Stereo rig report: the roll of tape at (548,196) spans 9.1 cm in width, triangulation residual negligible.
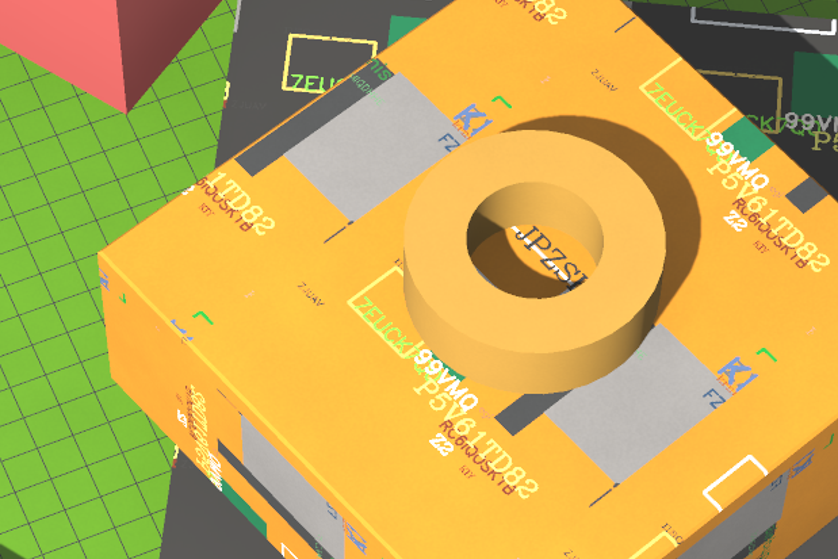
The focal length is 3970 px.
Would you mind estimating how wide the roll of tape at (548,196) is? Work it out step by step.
Real size: about 9.1 cm, as given
Answer: 9.1 cm
